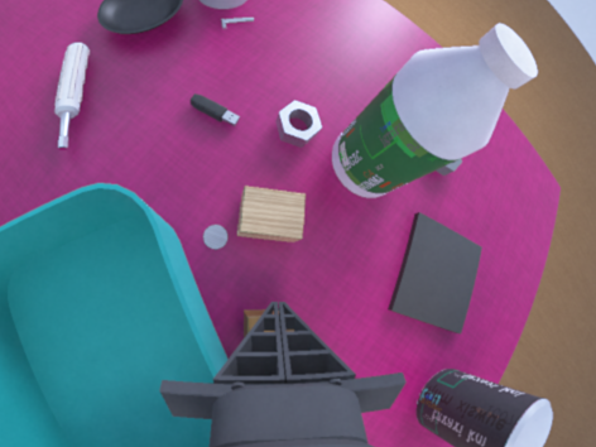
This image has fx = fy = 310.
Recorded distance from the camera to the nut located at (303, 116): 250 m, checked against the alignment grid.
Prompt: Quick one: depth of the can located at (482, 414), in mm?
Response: 173 mm or so.

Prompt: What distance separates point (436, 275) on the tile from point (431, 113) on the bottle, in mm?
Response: Close to 171 mm.

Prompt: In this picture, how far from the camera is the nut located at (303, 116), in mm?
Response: About 253 mm, going by the photo. Is 250 m a typo?

